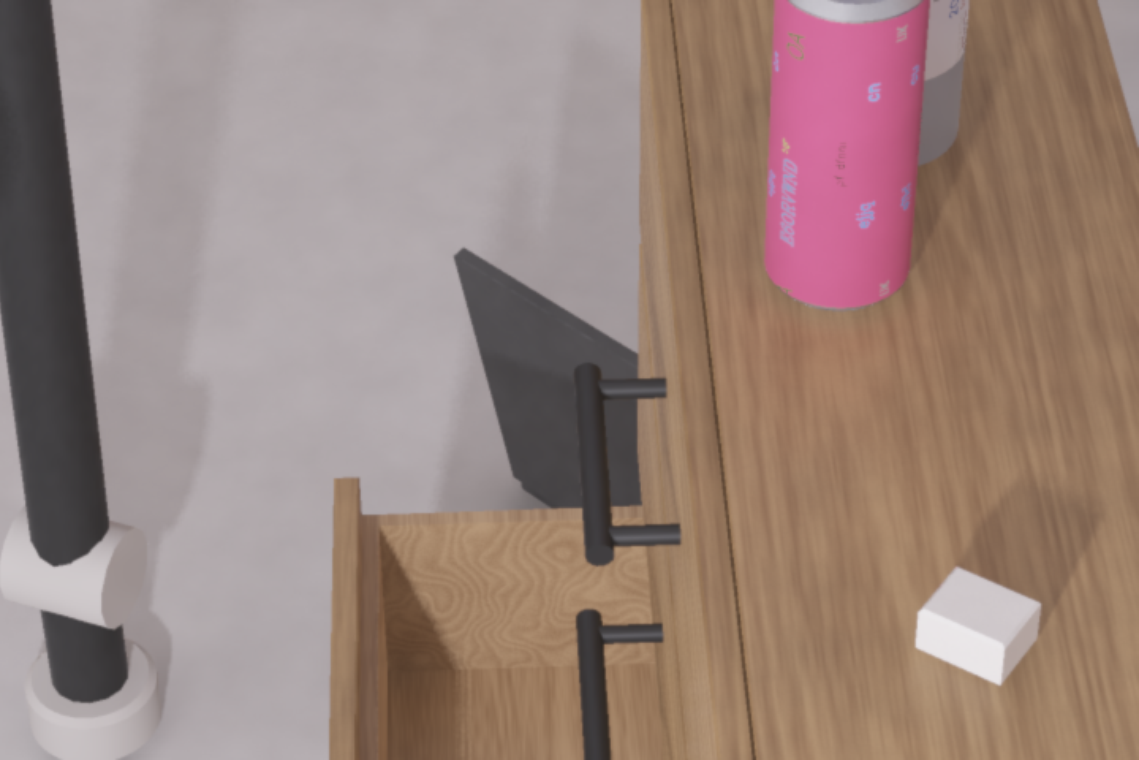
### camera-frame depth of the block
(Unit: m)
approx. 1.063m

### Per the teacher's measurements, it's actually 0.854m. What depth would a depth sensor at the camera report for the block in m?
0.854m

